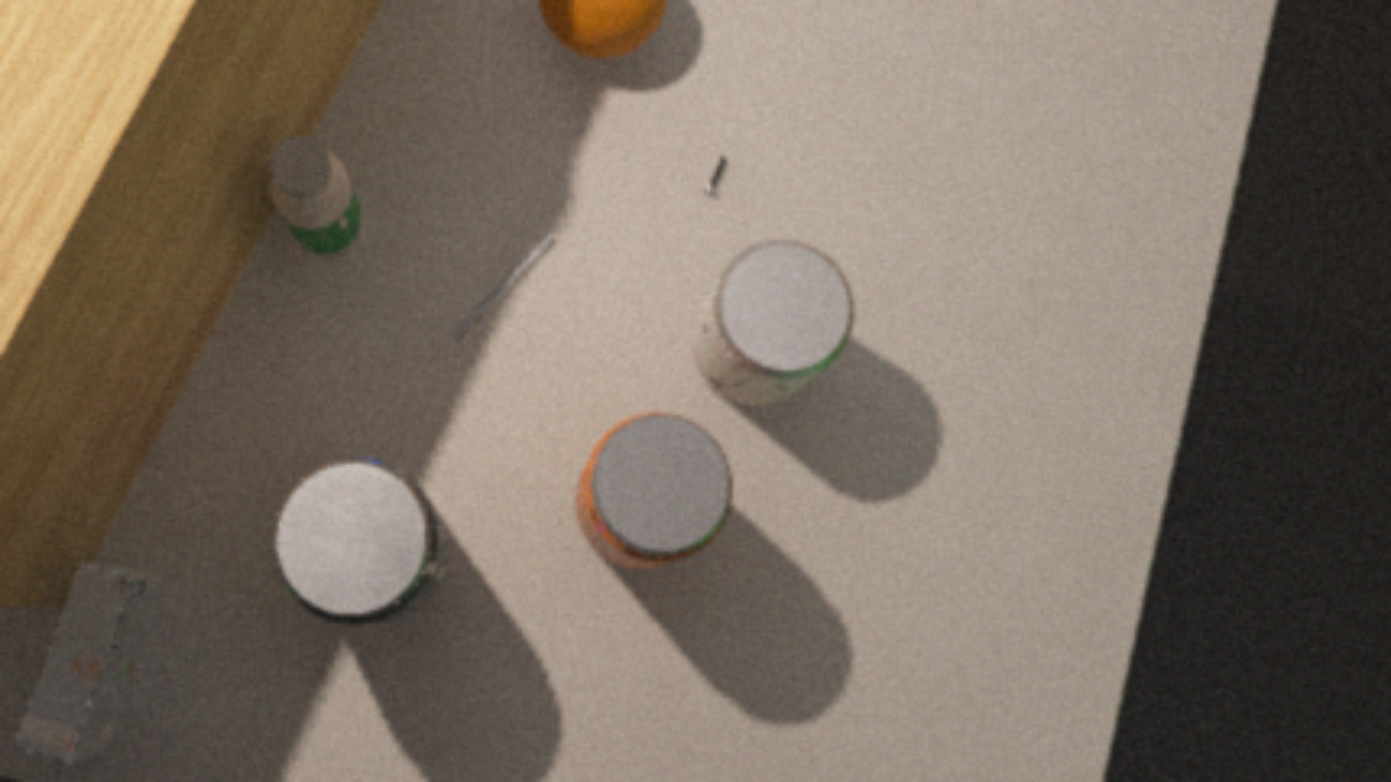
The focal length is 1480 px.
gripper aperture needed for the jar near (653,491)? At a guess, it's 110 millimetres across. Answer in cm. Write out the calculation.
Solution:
Depth ≈ 72.3 cm
Edges: (578, 489), (731, 489)
Size in pixels = 731 - 578 = 153 px
Real size = depth · size in pixels / focal length = 72.3 · 153 / 1480 = 7.5 cm
